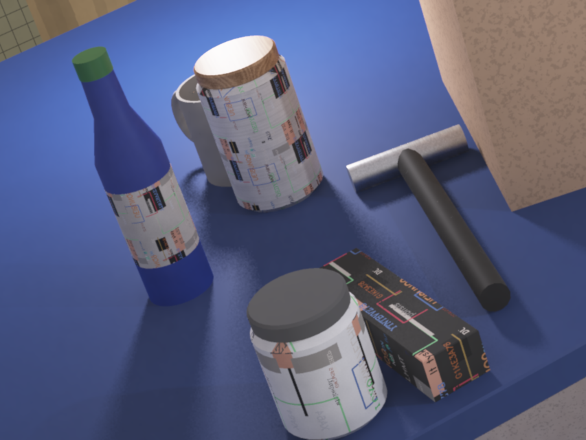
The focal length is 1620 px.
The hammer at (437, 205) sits 1367 millimetres from the camera.
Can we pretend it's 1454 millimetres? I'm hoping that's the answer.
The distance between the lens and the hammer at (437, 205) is 1367 millimetres.
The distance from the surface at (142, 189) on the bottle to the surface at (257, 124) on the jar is 150 millimetres.
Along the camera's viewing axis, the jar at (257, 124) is 1456 millimetres out.
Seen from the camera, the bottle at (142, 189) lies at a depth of 1356 millimetres.
